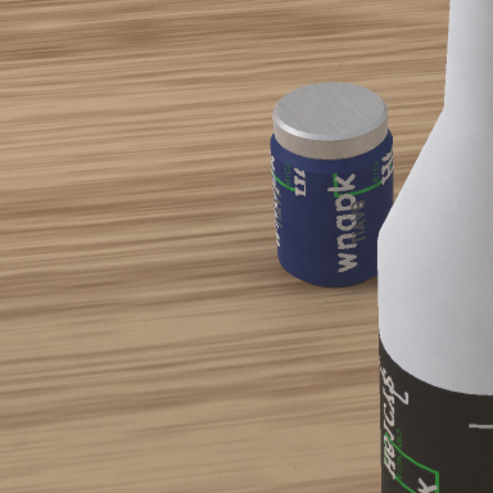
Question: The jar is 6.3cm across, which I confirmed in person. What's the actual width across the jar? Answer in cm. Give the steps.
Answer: True span = 6.3 cm (as stated)
So the width is 6.3 cm.
